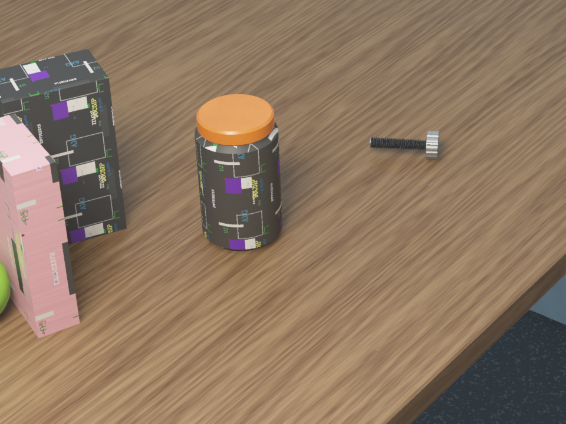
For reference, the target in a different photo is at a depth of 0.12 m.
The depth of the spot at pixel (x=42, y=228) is 1.21 m.
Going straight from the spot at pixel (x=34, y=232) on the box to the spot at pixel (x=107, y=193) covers 0.17 m.
